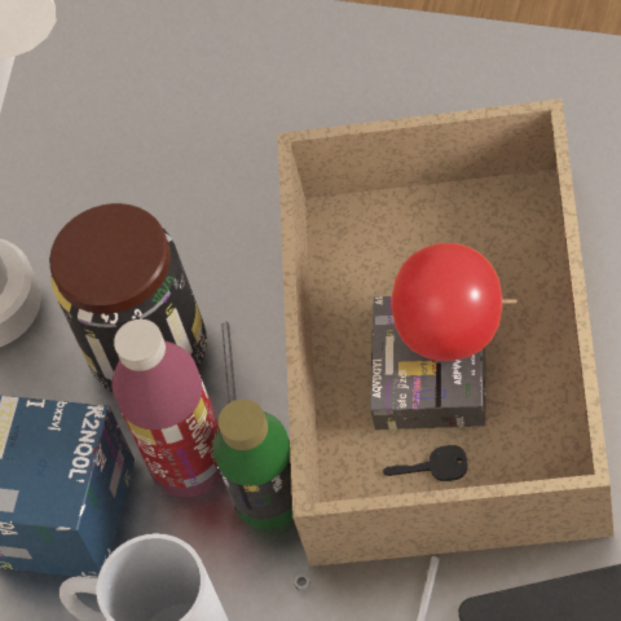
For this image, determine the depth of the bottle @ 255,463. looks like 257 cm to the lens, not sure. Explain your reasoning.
Physical size ≈ 4.7 cm
Edge pixels: (218, 465), (290, 462)
Apparent size = √((290 − 218)² + (465 − 462)²) = 72 px
Focal length ≈ 2220 px
Depth = focal length × physical size ÷ apparent size = 2220 × 4.7 ÷ 72 = 144.9 cm
